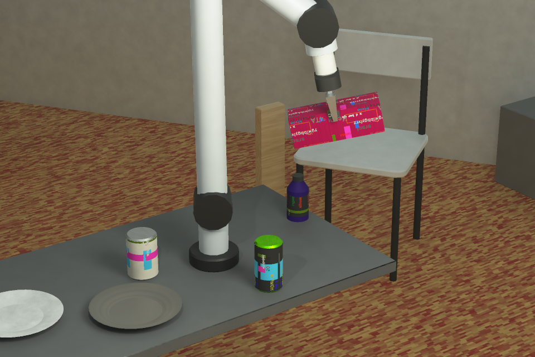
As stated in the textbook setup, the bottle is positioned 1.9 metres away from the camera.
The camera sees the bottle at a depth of 1.9 metres.
